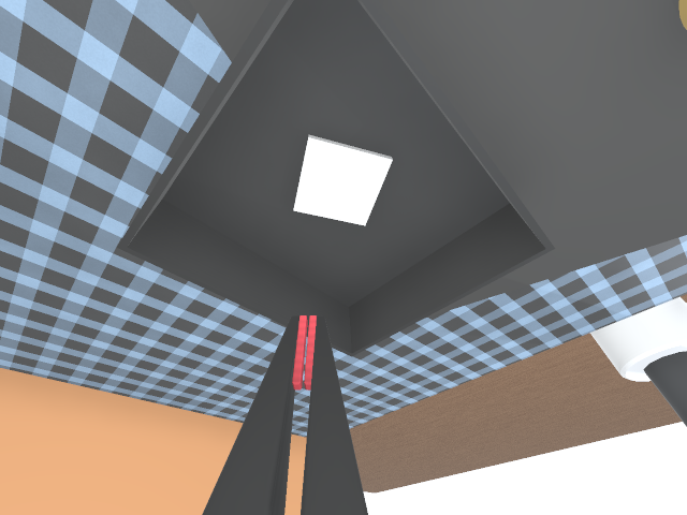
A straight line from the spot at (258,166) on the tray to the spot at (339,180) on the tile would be 4.5 cm long.
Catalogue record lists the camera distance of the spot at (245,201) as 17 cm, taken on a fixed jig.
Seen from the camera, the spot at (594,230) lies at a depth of 19.8 cm.
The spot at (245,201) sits 17 cm from the camera.
